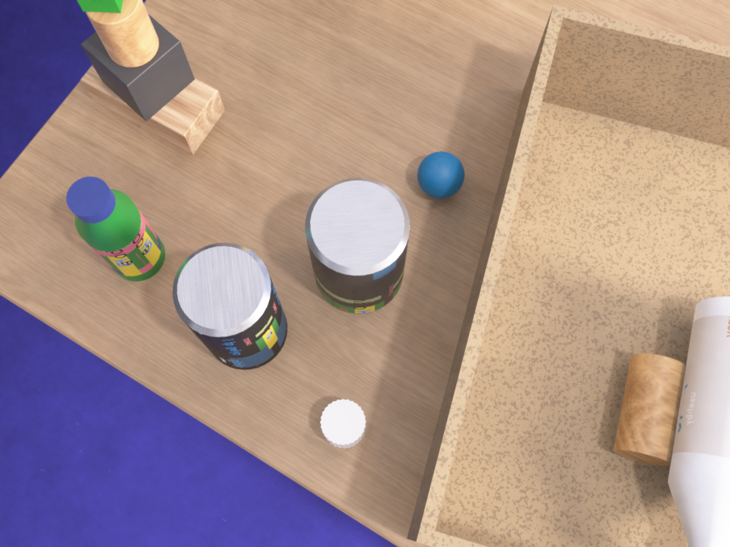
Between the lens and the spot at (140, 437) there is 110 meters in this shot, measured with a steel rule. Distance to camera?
It looks closer to 1.37 meters, so I'd double-check that 110 meters.

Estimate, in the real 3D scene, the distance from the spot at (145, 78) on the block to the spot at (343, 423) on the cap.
~0.31 meters.

